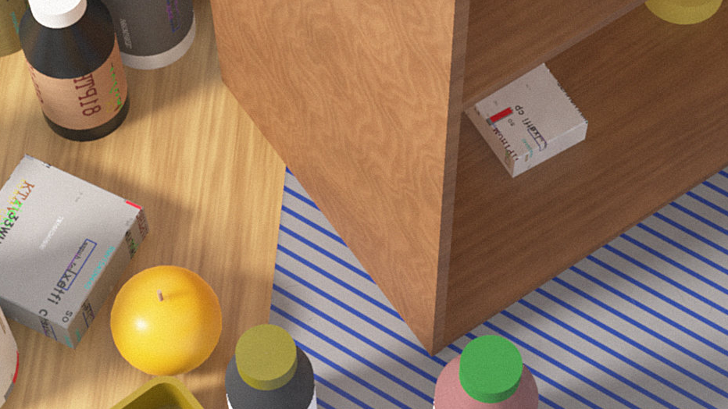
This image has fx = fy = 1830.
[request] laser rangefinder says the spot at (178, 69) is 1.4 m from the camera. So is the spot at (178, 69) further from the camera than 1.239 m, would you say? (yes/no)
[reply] Yes
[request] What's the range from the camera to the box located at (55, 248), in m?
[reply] Roughly 1.287 m
